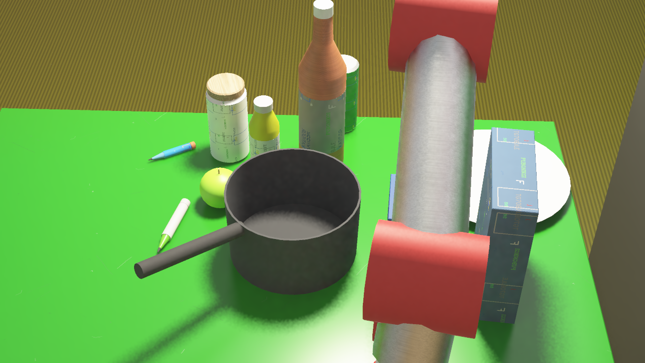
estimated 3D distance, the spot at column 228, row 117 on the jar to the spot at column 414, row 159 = 81.8 centimetres
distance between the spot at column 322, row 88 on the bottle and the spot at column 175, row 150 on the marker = 29.9 centimetres
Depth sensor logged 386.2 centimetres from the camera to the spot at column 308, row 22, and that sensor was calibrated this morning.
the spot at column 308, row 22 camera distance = 386.2 centimetres
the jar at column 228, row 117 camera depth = 169.5 centimetres
